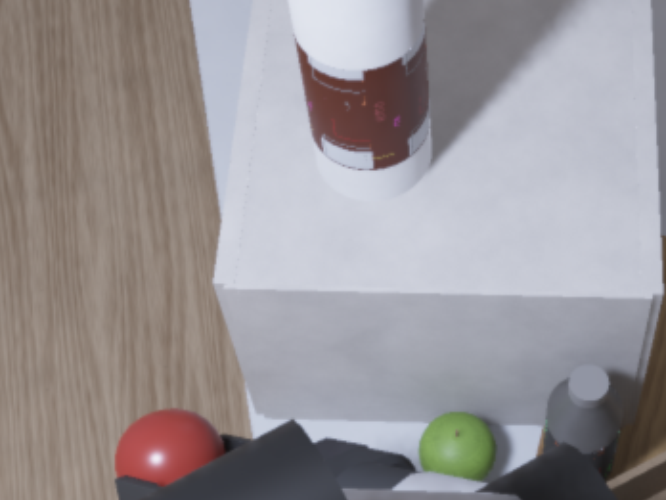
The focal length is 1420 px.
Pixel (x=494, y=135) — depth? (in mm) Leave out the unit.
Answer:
1084
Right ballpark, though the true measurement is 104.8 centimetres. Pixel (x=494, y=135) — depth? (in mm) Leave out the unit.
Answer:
1048
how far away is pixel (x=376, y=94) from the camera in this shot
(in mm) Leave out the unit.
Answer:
922
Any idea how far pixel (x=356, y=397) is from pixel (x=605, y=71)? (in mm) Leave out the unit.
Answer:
322
